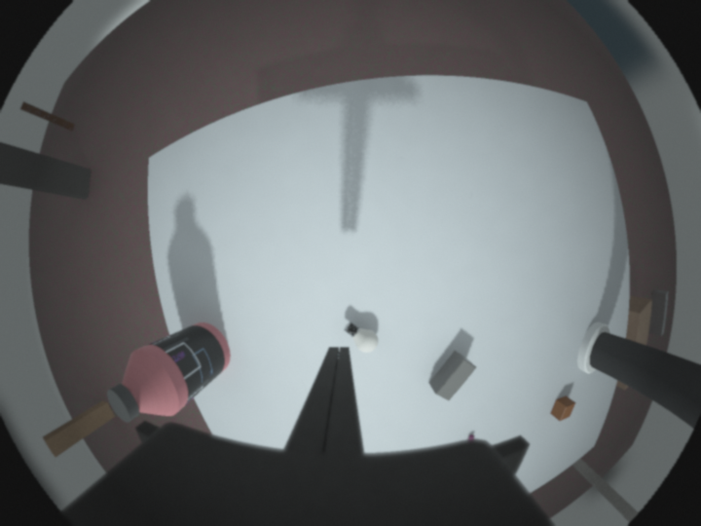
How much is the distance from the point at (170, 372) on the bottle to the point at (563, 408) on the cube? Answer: around 52.6 cm
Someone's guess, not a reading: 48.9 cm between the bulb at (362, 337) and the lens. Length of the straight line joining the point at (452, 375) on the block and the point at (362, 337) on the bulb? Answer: around 10.8 cm
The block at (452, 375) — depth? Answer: around 21.8 cm
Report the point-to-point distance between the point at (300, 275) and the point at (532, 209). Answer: around 29.9 cm
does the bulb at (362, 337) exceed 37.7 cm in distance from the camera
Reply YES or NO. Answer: NO
